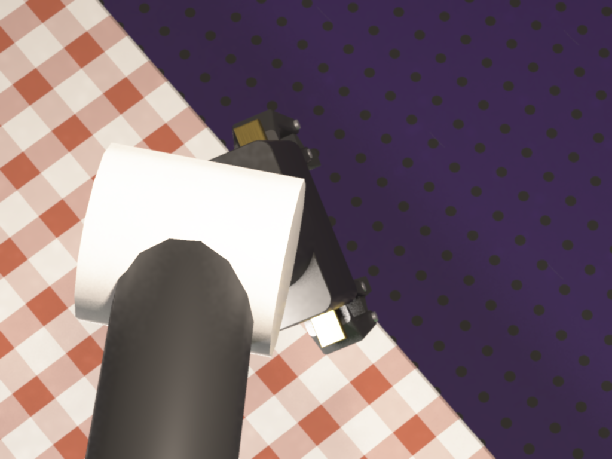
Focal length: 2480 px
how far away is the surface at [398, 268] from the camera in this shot Around 100.3 in.
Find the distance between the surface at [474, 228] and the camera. Around 101 in.
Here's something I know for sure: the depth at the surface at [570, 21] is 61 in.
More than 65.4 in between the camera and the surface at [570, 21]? No.
